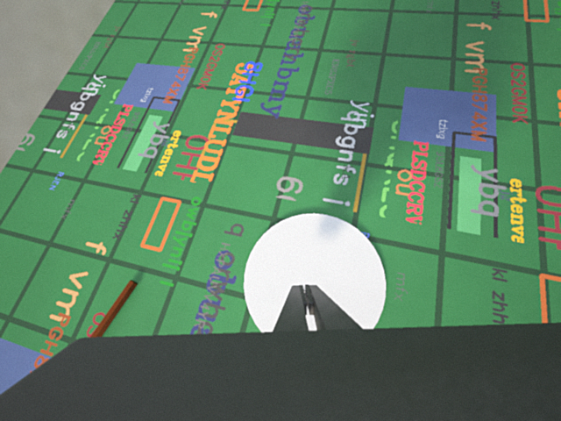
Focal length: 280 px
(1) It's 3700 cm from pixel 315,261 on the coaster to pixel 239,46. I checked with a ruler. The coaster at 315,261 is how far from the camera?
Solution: About 18.4 cm.
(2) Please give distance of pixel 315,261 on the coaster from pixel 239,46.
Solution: About 22.8 cm, going by the photo. Is 3700 cm a typo?
